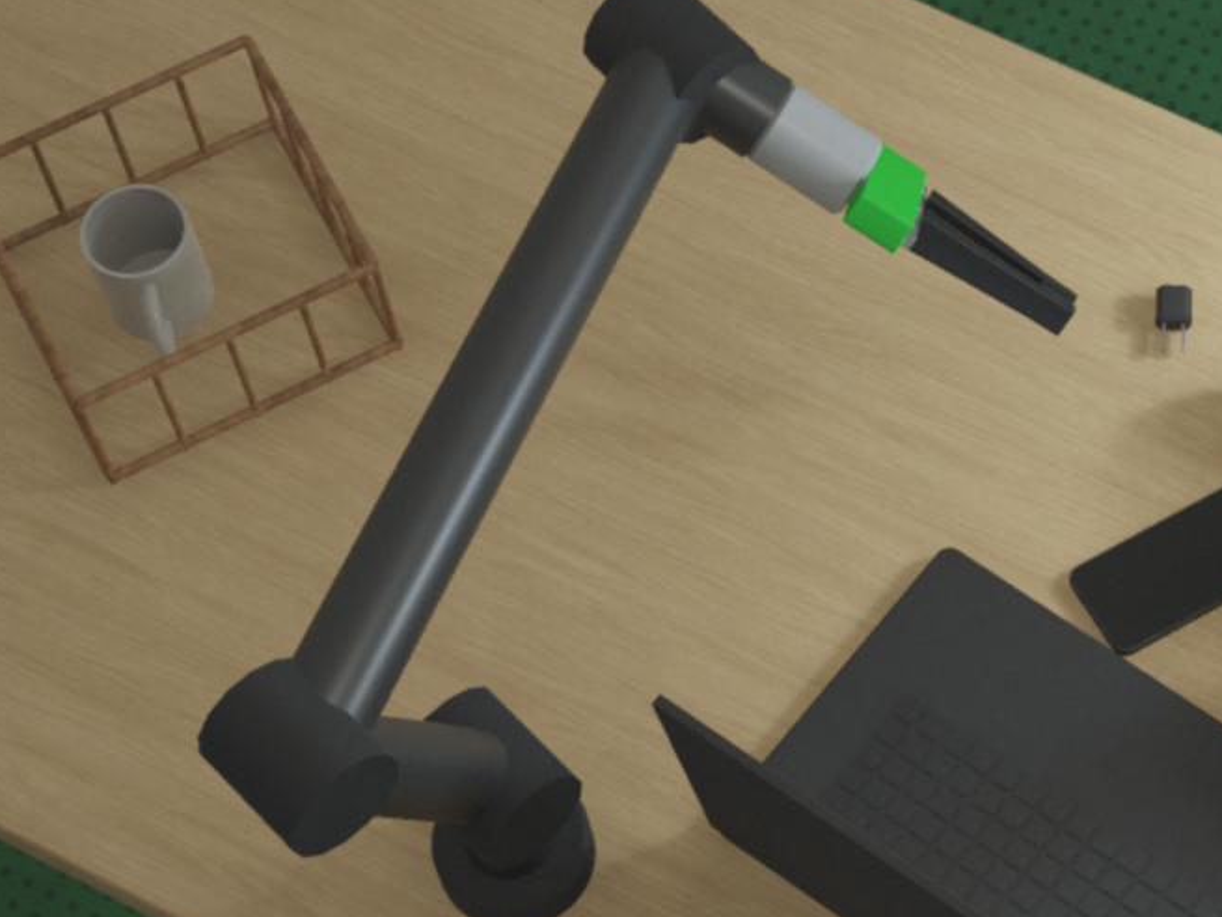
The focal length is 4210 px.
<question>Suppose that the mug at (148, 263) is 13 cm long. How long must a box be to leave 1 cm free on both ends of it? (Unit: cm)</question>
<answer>15 cm</answer>
